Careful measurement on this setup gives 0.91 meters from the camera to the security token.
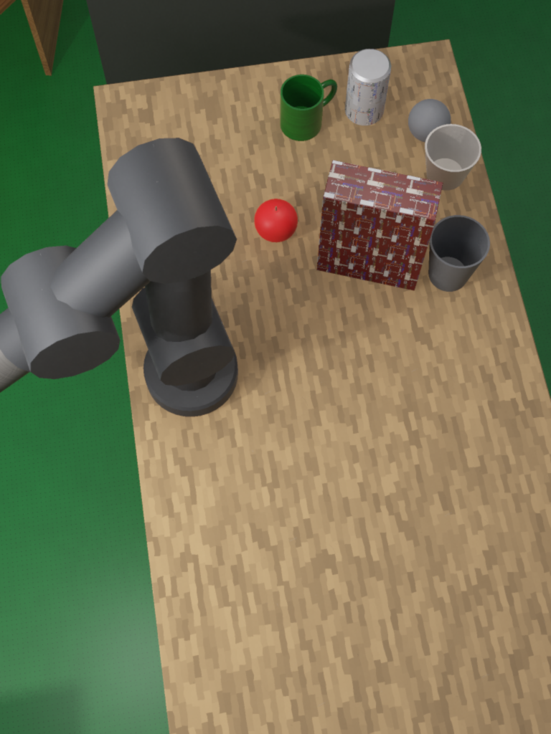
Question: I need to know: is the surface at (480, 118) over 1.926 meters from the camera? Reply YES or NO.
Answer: YES

